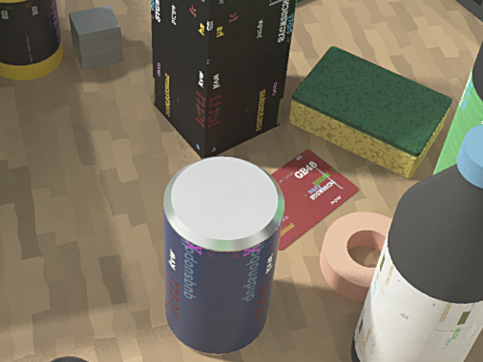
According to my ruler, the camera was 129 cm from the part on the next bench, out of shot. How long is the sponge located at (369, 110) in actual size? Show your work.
Depth ≈ 64.9 cm
Opposite edges: (304, 79), (433, 140)
Apparent span = √((433 − 304)² + (140 − 79)²) = 143 px
Focal length ≈ 850 px
True span = depth × apparent span / focal length = 64.9 × 143 / 850 = 10.9 cm
